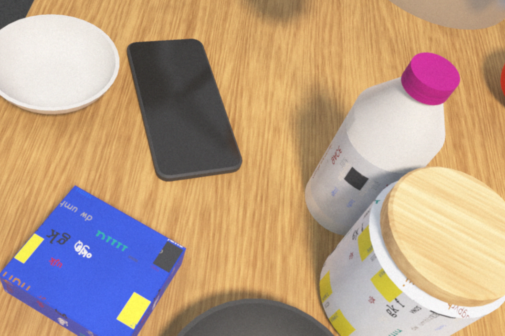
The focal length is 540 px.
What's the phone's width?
7 centimeters wide.
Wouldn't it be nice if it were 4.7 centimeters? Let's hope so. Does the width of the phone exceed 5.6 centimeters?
Yes
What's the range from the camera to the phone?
Approximately 44.9 centimeters.
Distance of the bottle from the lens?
Estimated at 33.2 centimeters.
